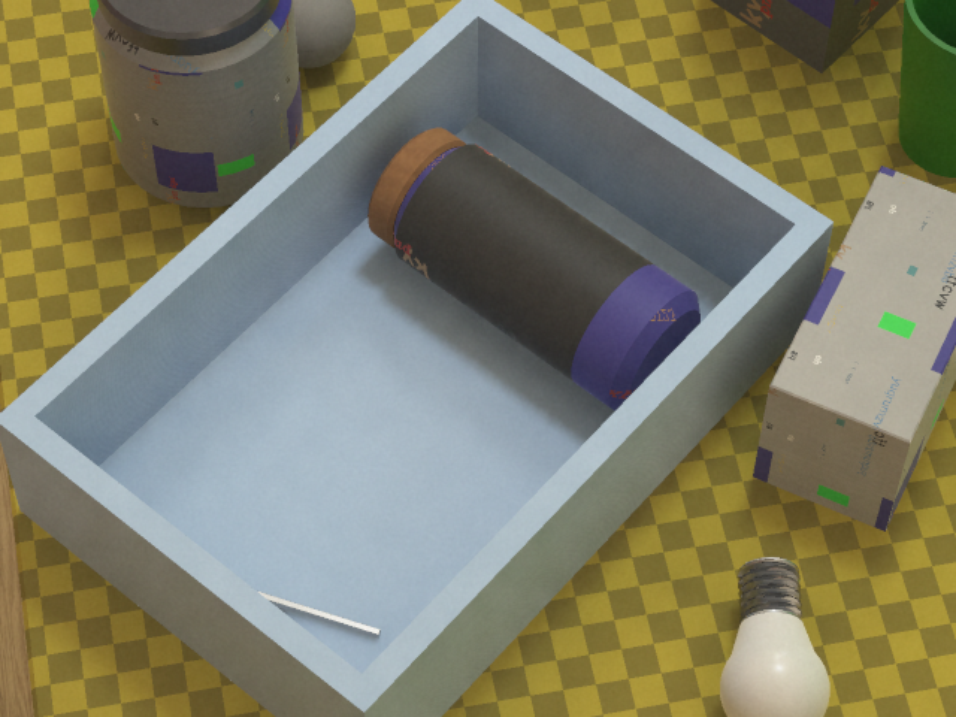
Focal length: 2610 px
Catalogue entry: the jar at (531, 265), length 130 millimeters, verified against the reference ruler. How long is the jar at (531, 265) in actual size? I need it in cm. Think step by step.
True size: about 13.0 cm (given)
So the length is 13.0 cm.
